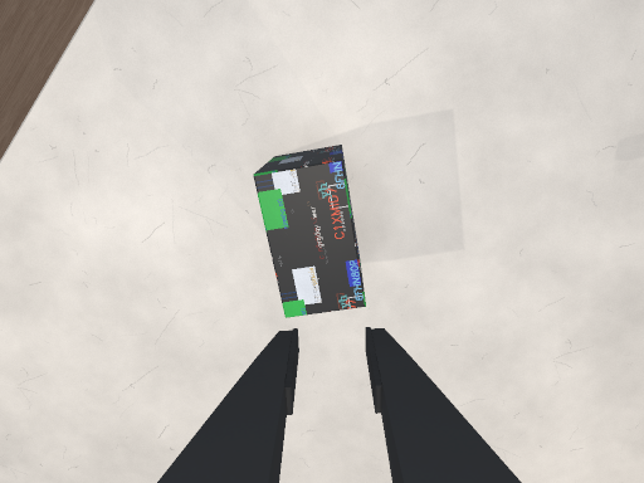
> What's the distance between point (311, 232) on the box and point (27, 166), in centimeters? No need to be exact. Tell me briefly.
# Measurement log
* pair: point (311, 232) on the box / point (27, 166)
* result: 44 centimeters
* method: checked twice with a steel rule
Straight line: 44 centimeters.
